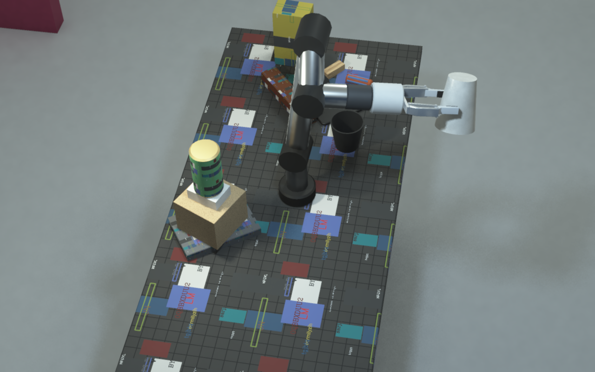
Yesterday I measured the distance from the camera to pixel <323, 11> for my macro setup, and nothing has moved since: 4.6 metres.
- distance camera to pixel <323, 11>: 4.6 metres
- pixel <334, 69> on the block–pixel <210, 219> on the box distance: 0.8 metres
